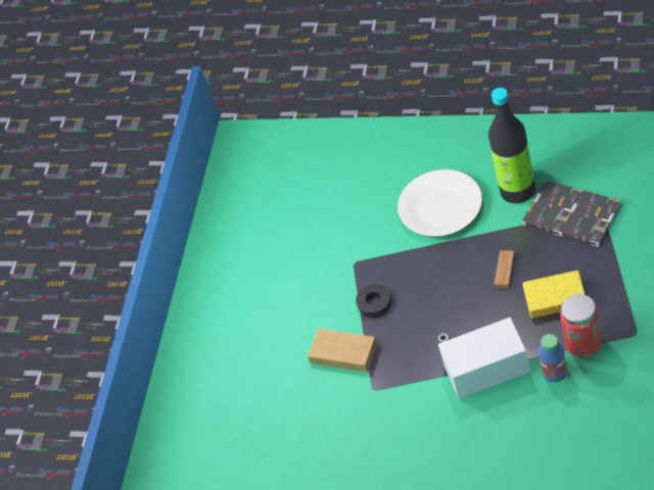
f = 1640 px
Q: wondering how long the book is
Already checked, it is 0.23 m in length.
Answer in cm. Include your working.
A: Physical size ≈ 23.0 cm (given)
So the length is 23.0 cm.
